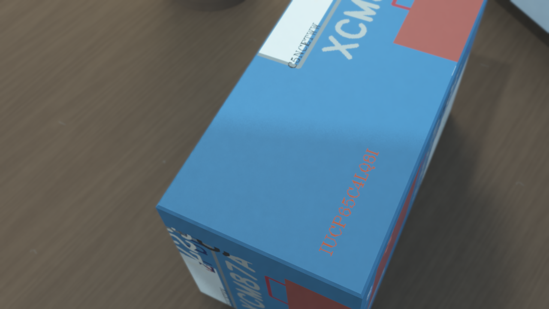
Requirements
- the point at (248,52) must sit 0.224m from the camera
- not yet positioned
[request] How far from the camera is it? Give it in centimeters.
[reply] 29.7 cm from the camera.
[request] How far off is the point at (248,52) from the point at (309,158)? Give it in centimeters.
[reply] Roughly 14.2 cm in a straight line.
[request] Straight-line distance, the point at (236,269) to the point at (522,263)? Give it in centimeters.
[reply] About 12.3 cm apart.
